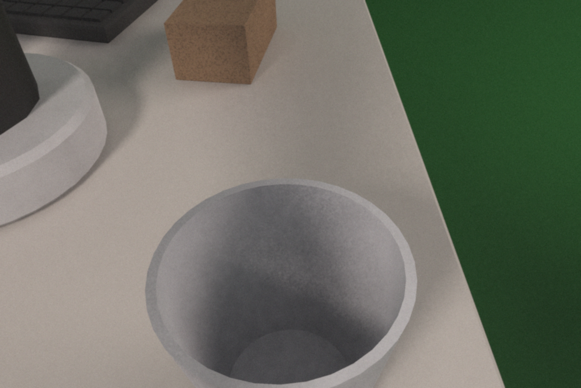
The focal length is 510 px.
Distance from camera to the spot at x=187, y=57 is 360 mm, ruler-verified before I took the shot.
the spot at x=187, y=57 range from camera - 360 mm
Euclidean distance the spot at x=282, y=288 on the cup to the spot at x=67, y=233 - 132 mm
